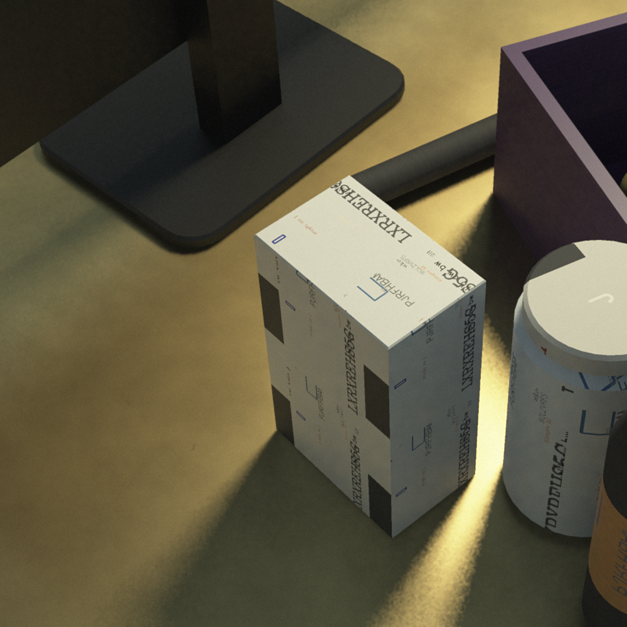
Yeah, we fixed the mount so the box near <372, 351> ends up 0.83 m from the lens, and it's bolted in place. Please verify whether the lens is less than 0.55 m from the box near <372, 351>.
No.
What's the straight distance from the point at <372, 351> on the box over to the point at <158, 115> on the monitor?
0.464 m.
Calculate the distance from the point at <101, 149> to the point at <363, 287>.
0.426 m.
